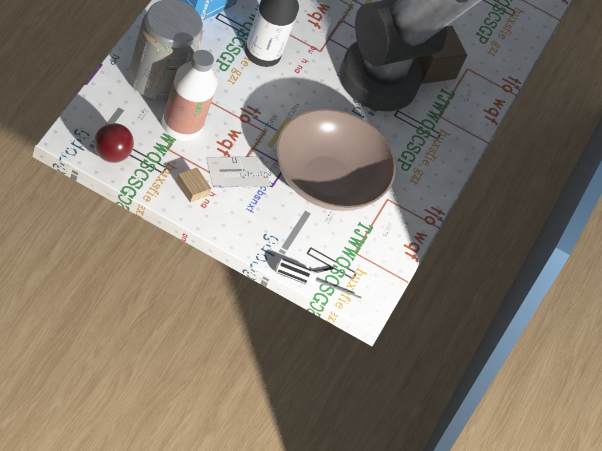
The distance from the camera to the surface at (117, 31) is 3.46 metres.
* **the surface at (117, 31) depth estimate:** 3.46 metres
